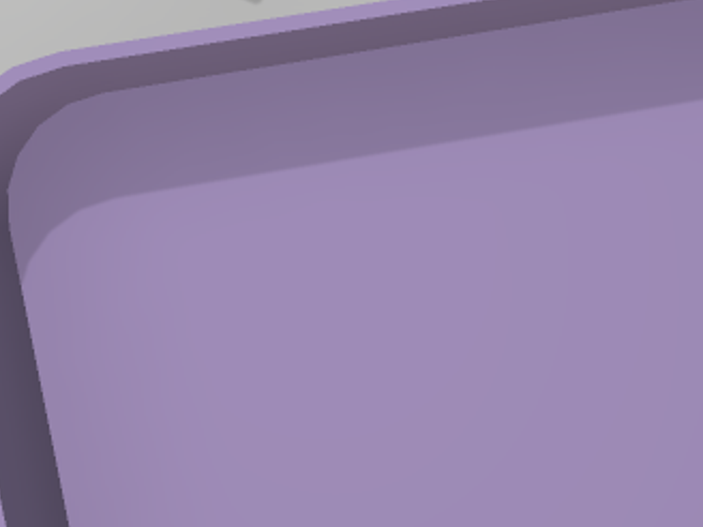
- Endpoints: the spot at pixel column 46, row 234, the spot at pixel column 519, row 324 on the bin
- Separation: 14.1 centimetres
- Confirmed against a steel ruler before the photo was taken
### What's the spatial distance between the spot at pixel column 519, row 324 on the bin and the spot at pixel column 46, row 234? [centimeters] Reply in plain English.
14.1cm

